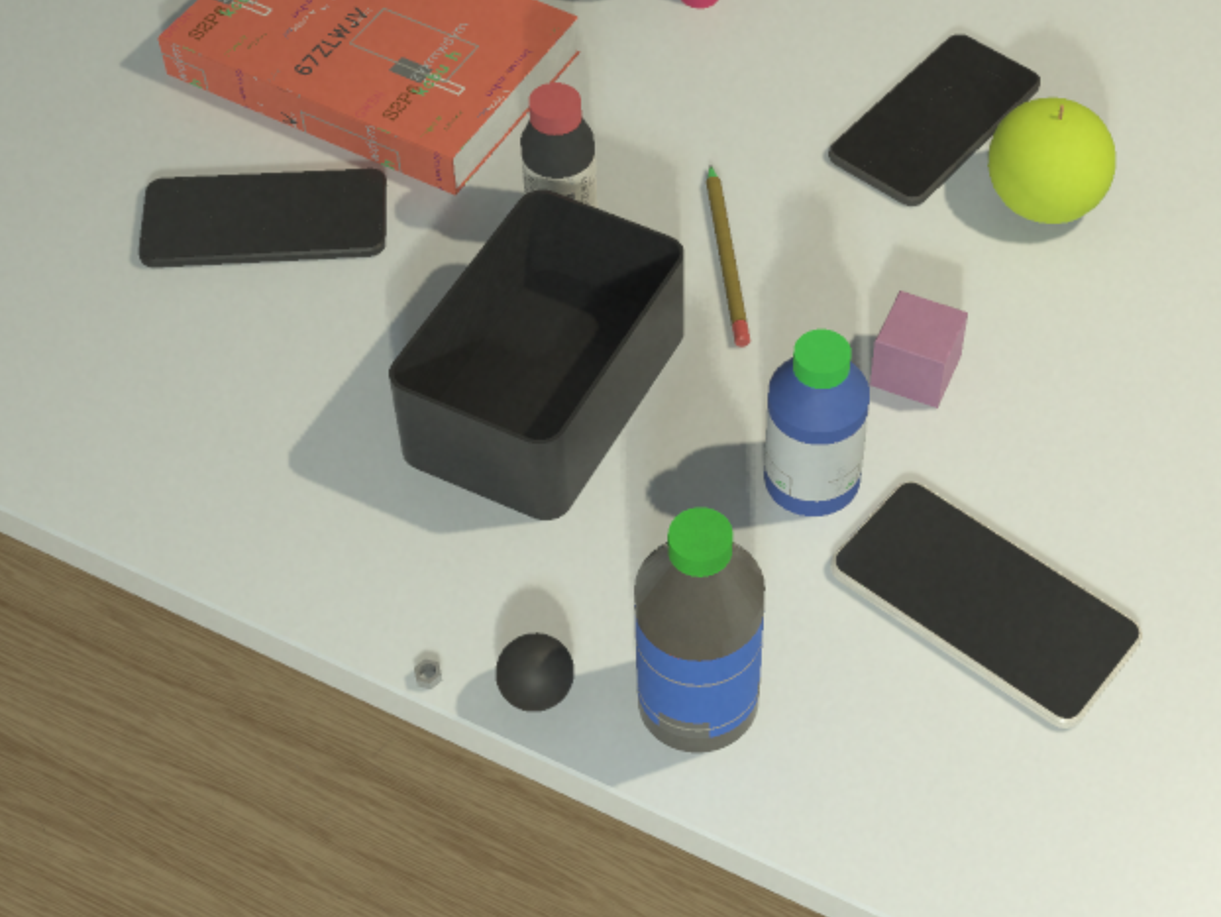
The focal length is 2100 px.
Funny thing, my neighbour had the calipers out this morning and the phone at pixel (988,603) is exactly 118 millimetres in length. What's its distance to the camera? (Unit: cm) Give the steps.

True size ≈ 11.8 cm (as stated)
Opposite edges: (866, 520), (1109, 682)
Size in pixels = √((1109 − 866)² + (682 − 520)²) = 292 px
Depth = focal length × true size ÷ size in pixels = 2100 × 11.8 ÷ 292 = 84.9 cm
